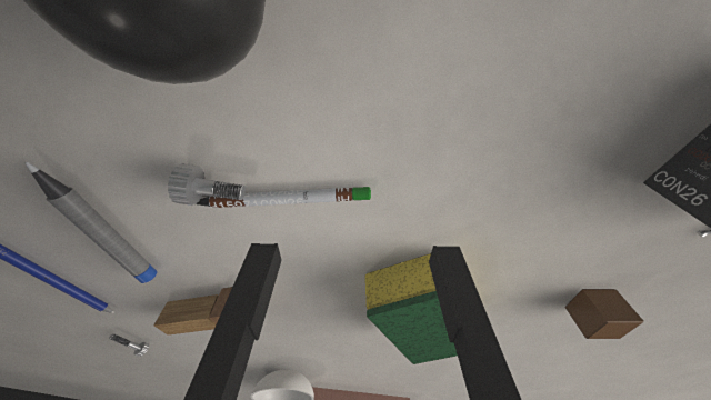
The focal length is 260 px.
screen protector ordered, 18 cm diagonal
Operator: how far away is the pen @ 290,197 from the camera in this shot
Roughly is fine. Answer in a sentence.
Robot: The pen @ 290,197 sits about 17 cm away.
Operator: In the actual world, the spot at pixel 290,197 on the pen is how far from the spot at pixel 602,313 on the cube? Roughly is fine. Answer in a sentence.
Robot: It comes to 29 cm.
